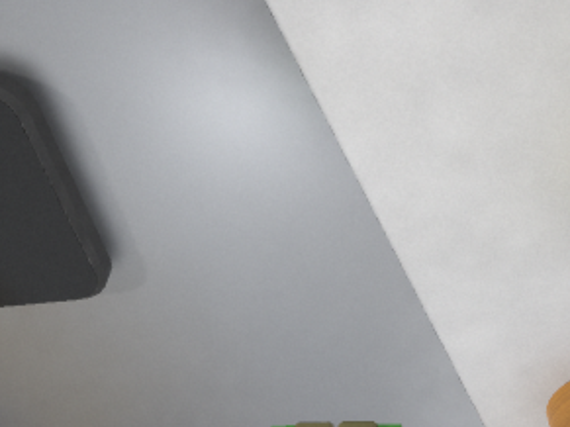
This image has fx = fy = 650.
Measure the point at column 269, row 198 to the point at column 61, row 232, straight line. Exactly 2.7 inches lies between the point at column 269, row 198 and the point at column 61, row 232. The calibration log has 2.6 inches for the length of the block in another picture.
A straight line from the point at column 269, row 198 to the point at column 61, row 232 would be 2.7 inches long.
